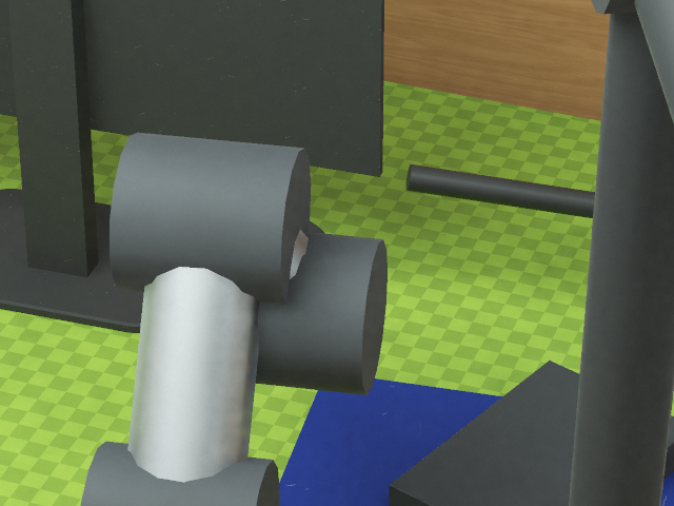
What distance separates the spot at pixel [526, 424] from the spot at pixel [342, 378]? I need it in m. 0.37 m
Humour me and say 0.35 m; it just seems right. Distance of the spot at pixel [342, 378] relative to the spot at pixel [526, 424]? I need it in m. 0.37 m
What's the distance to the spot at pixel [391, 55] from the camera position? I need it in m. 2.64 m
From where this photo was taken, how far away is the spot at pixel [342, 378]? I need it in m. 1.81 m
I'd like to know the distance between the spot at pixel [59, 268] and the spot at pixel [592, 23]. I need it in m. 0.55 m
